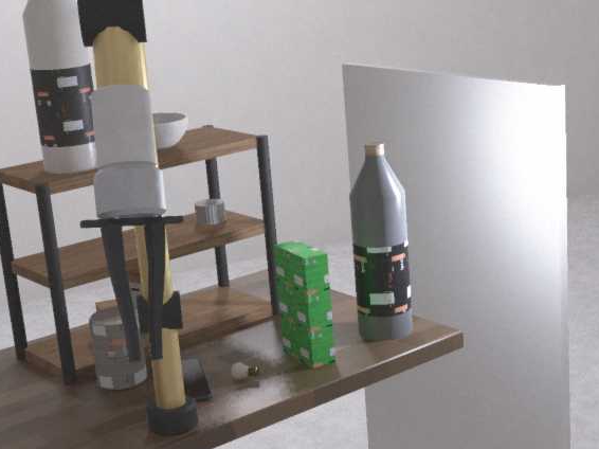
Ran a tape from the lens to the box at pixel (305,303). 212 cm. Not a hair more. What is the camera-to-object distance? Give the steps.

Depth = 212.0 cm, as given
No estimate is needed, so the answer is 212.0 cm.
